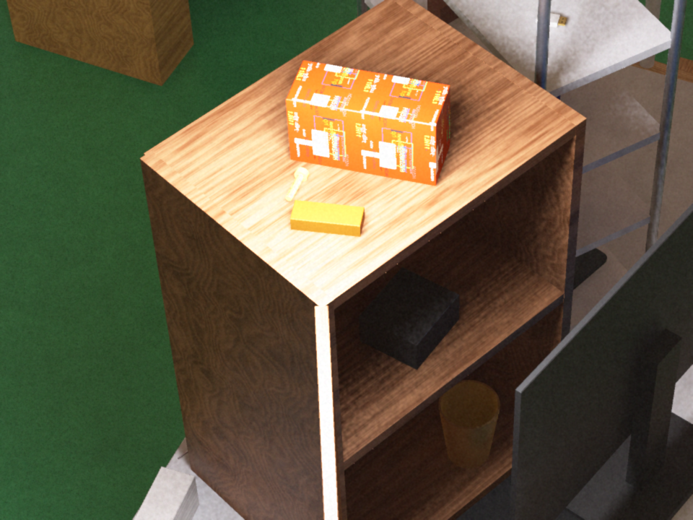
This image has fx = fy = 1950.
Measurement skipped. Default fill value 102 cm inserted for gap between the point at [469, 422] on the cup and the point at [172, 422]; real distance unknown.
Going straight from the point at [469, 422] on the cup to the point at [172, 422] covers 124 cm.
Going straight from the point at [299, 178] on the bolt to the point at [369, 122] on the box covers 11 cm.
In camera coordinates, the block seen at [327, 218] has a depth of 212 cm.
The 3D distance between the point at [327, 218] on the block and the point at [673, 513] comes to 75 cm.
